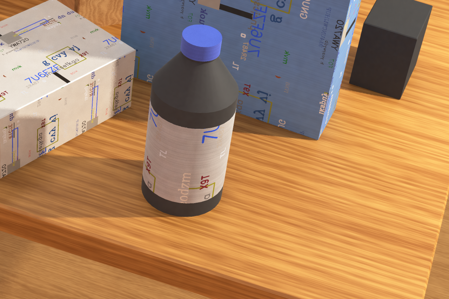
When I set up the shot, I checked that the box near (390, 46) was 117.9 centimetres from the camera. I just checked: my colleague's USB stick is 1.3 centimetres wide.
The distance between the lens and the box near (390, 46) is 117.9 centimetres.
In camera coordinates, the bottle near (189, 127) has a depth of 95.7 centimetres.
